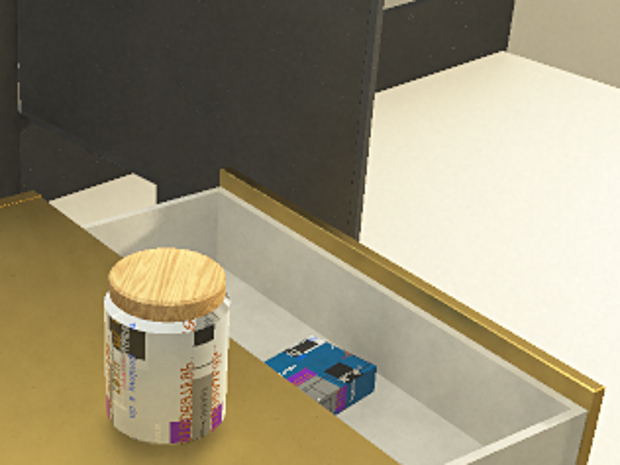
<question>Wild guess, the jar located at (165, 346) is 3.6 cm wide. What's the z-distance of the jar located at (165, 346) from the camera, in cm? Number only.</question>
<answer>81.1</answer>
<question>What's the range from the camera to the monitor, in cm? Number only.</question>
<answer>134.2</answer>
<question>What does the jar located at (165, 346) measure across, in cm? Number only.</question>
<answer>7.7</answer>
